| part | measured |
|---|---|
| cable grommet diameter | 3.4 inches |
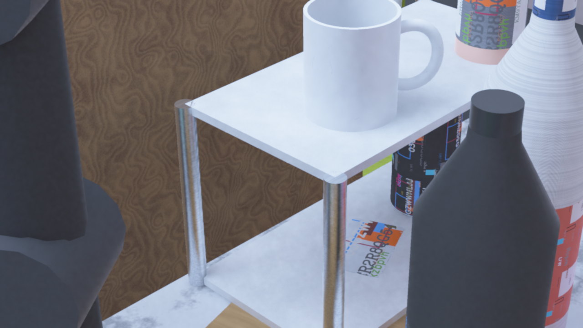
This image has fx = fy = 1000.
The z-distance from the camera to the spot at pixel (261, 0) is 45.7 inches.
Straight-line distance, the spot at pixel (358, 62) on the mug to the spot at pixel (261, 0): 16.8 inches.
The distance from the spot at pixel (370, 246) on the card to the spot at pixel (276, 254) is 3.6 inches.
